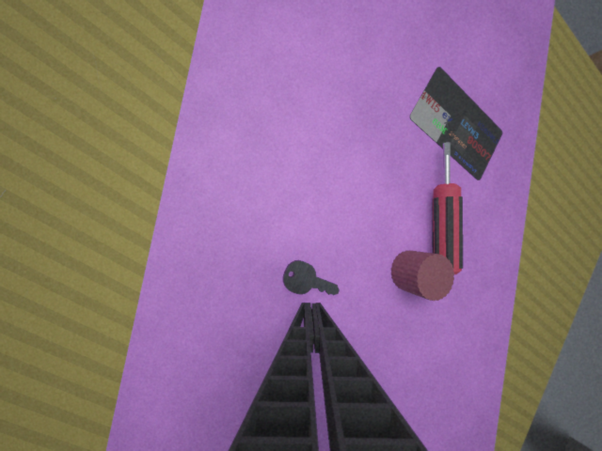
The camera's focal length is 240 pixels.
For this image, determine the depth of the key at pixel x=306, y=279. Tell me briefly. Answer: Close to 16 cm.
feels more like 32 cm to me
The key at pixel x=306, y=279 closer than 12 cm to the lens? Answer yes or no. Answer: no
